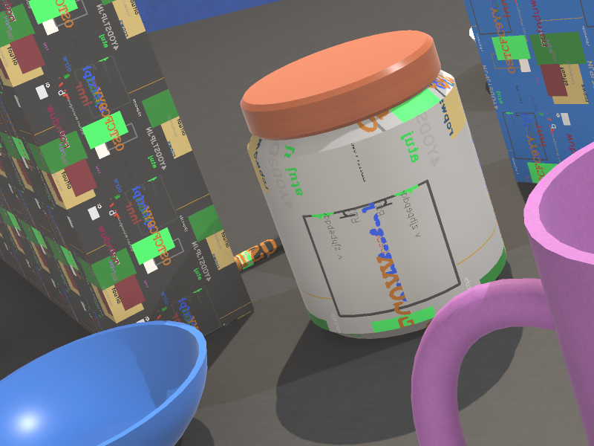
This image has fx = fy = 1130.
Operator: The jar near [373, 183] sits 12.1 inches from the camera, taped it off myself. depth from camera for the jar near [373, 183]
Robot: 12.1 inches
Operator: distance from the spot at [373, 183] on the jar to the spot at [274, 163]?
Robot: 1.2 inches
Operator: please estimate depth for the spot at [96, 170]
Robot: 13.7 inches
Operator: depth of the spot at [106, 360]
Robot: 13.5 inches
